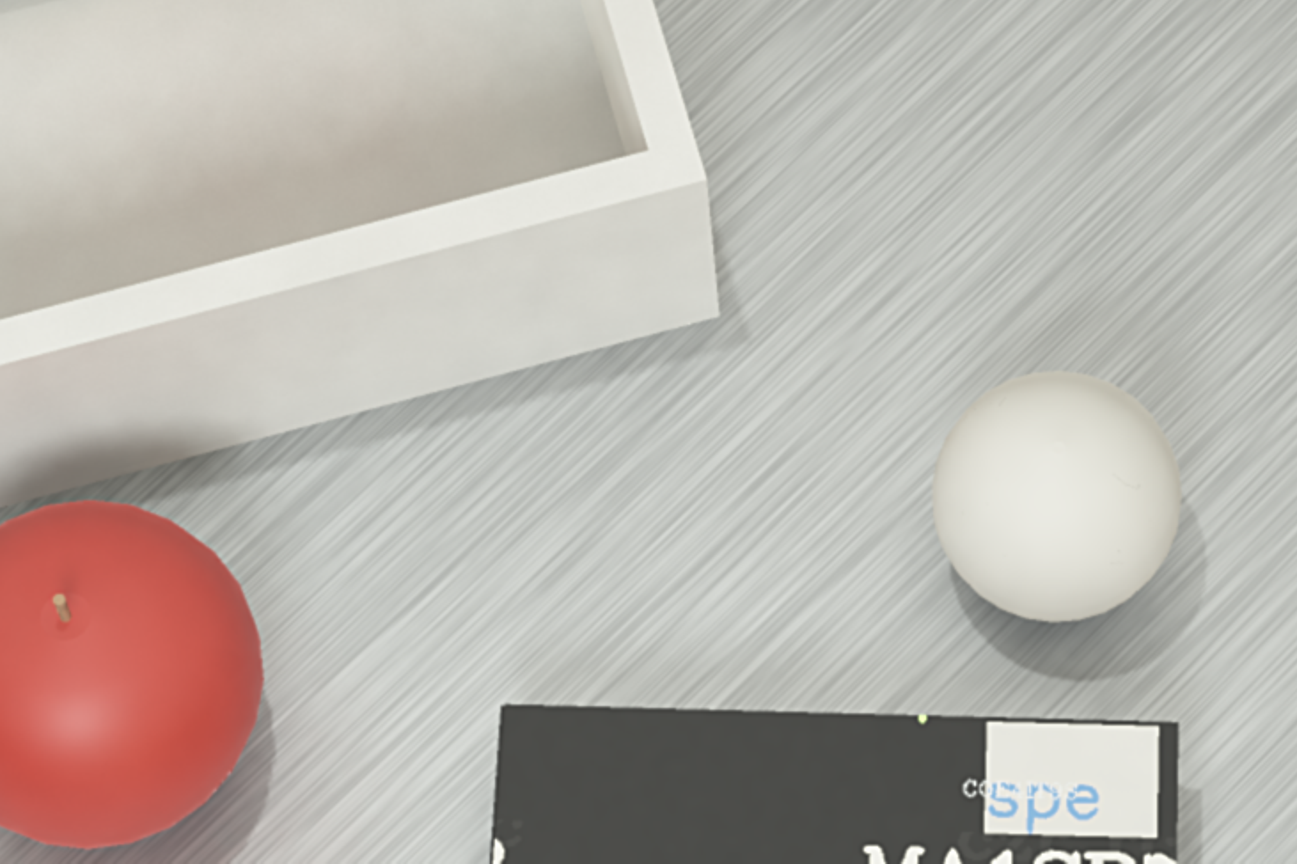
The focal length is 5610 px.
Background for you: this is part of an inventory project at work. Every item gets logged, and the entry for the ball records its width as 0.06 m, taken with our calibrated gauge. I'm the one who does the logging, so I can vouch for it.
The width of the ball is 0.06 m.
